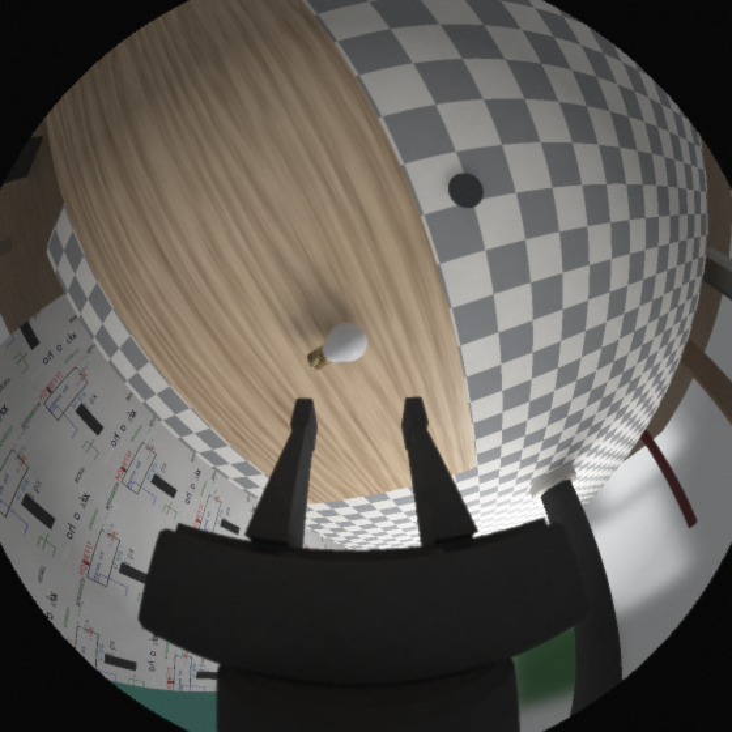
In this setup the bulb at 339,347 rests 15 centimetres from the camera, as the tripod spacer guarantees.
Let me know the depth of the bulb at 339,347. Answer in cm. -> 15 centimetres
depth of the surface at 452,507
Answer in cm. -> approximately 6.9 centimetres
